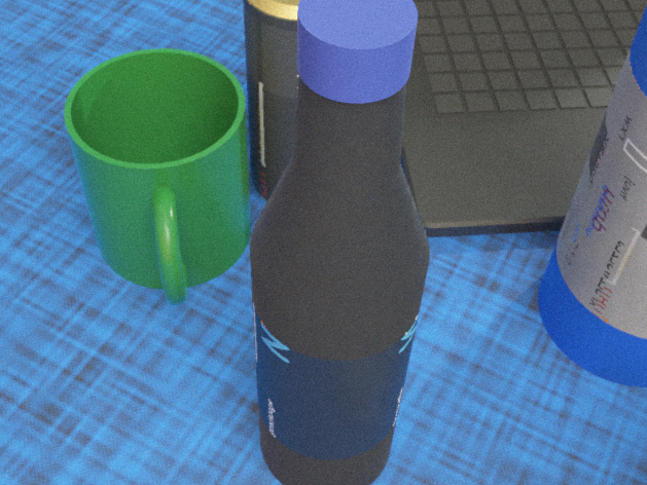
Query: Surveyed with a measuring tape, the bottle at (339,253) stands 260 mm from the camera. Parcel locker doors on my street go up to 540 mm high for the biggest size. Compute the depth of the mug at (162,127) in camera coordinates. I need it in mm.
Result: 472 mm
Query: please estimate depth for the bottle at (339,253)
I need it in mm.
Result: 260 mm
